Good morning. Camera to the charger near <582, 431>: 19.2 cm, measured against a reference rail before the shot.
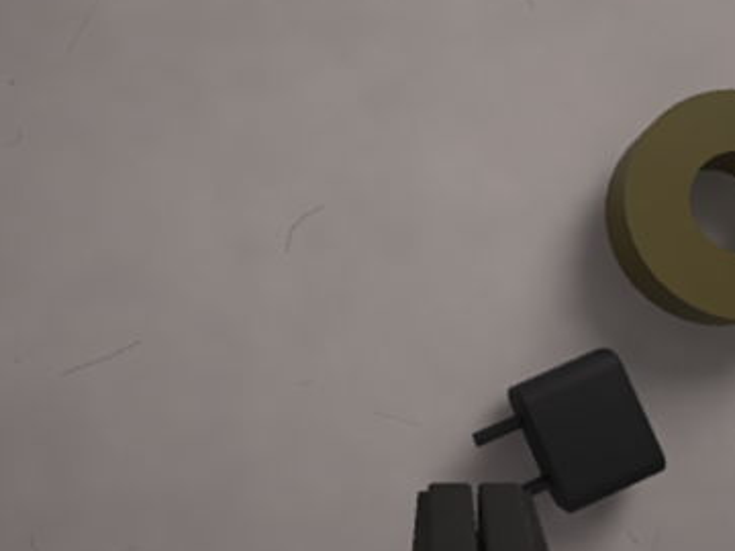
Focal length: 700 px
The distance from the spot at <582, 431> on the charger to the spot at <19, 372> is 16.8 cm.
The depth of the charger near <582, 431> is 19.2 cm.
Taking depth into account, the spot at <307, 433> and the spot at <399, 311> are 4.7 cm apart.
